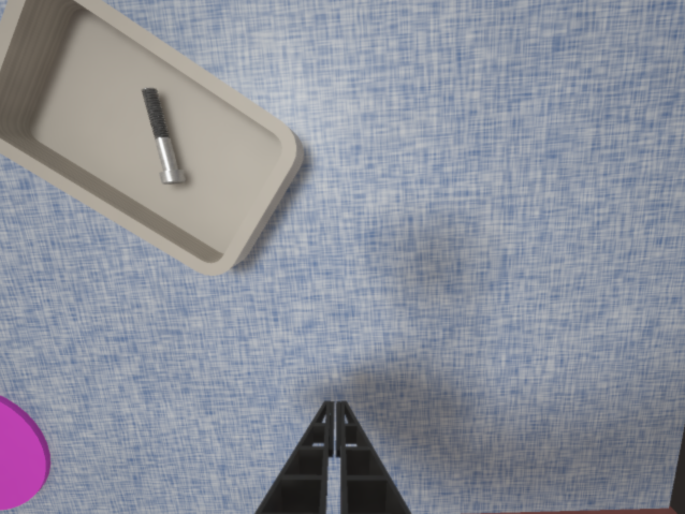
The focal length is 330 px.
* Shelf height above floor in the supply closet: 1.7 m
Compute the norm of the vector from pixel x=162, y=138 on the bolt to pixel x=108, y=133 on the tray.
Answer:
approx. 0.04 m
